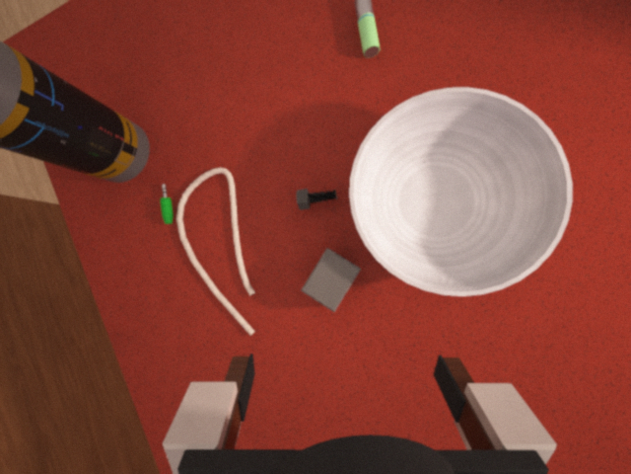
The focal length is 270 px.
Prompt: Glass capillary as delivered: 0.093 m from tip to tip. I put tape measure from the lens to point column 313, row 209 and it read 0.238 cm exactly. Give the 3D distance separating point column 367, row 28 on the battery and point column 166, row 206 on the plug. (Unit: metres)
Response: 0.237 m.

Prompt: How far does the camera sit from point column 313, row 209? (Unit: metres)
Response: About 0.238 m, going by the photo. Is 0.238 cm a typo?

